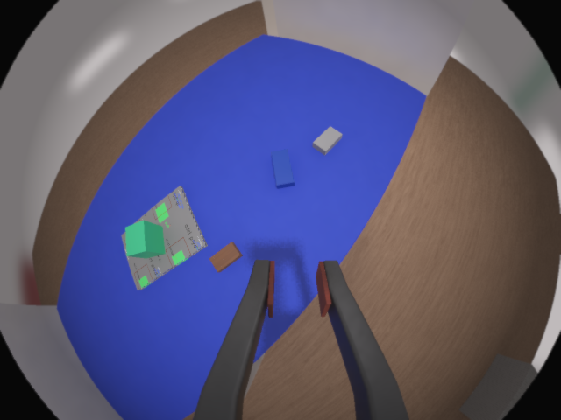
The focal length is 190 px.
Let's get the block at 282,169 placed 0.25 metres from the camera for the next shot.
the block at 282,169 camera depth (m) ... 0.284
